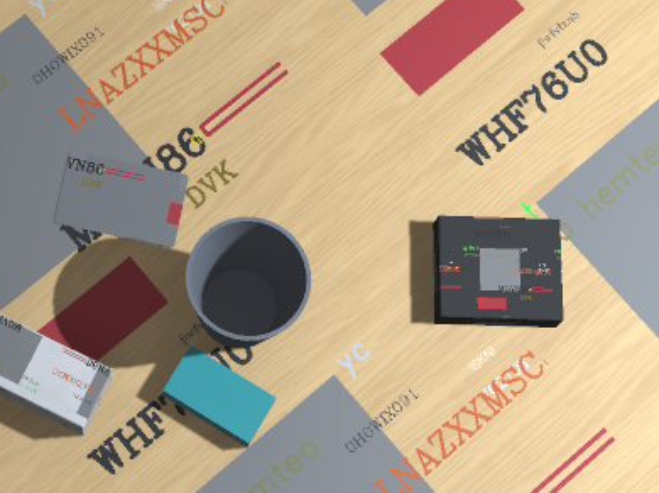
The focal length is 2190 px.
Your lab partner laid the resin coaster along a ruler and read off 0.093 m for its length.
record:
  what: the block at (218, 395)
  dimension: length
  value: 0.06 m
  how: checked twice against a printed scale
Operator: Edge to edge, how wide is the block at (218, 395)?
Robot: 0.03 m
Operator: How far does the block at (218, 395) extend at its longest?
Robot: 0.06 m
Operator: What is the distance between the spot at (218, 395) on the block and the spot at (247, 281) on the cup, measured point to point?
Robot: 0.08 m
